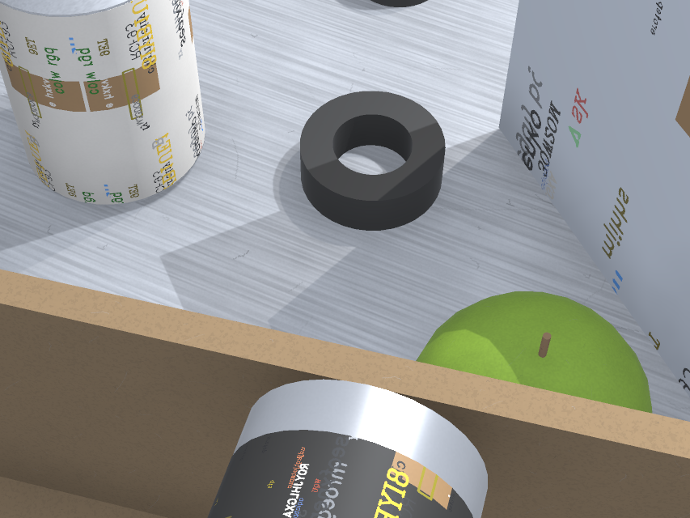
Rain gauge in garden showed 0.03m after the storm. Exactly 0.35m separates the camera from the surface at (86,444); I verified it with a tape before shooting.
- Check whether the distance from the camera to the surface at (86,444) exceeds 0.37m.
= no
